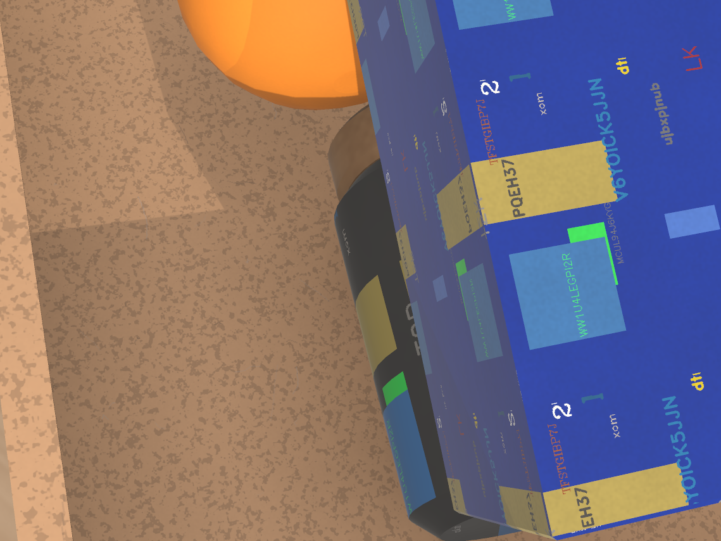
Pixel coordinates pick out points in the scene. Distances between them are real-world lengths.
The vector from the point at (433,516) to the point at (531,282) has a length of 101 mm.
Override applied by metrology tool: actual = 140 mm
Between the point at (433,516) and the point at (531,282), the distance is 140 mm.
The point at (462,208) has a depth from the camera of 257 mm.
